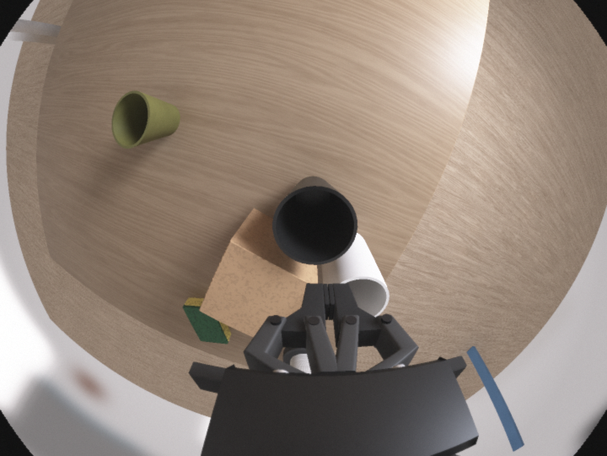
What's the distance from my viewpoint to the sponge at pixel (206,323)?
0.34m
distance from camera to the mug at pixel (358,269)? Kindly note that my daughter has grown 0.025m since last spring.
0.205m
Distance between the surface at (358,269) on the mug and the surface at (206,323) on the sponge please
0.294m
